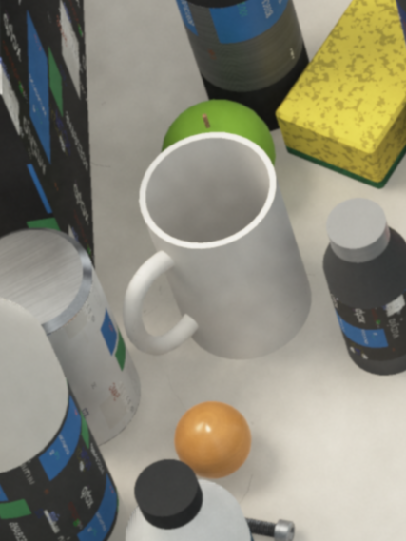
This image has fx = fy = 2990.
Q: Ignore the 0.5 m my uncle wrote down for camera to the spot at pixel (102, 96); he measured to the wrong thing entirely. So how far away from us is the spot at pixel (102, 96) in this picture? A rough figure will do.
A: 1.7 m.
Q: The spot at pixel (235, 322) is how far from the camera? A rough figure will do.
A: I'd say 1.5 m.
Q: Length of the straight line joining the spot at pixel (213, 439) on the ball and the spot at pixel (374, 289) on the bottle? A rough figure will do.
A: Approximately 0.1 m.
